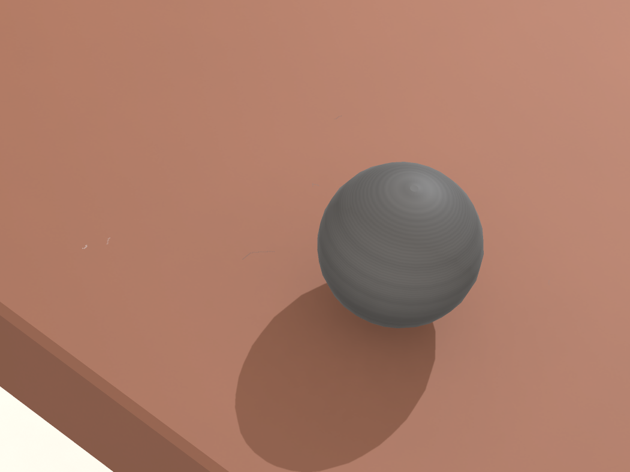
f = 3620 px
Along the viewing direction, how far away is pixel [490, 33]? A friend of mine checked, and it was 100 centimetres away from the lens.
100 centimetres
